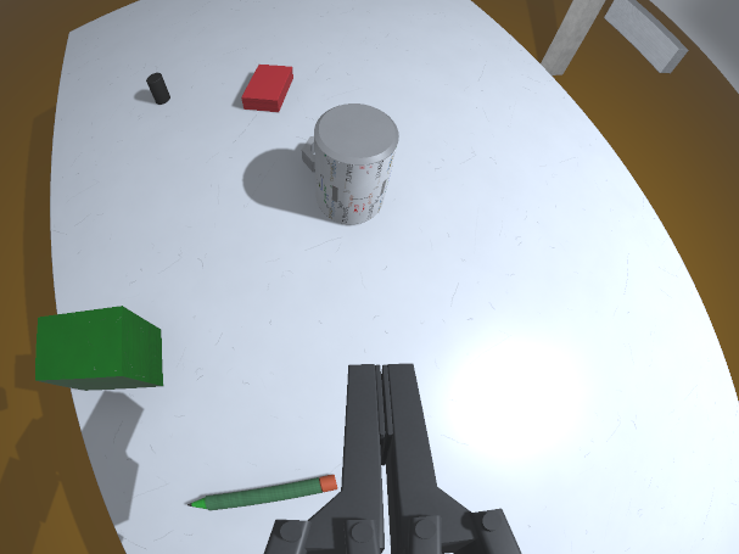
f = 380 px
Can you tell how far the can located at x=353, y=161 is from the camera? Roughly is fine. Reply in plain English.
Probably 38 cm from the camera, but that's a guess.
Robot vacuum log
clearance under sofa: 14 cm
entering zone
That's 30 cm.
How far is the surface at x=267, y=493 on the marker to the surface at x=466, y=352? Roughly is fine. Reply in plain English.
roughly 23 cm
